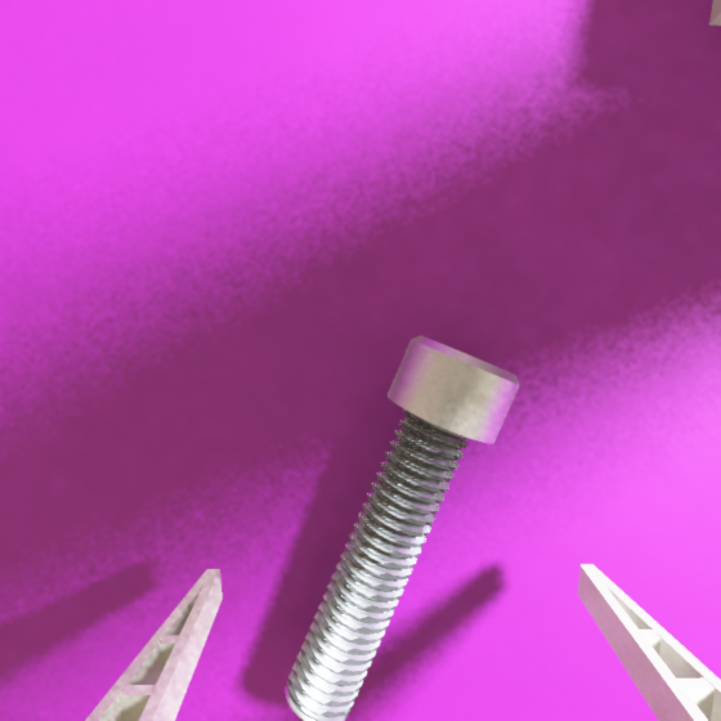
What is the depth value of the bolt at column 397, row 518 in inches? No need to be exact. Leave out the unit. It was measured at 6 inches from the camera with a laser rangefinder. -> 6
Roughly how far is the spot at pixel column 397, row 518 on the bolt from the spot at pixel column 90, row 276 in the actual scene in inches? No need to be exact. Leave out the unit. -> 6
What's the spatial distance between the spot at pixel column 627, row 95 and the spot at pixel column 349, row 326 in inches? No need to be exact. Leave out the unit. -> 5
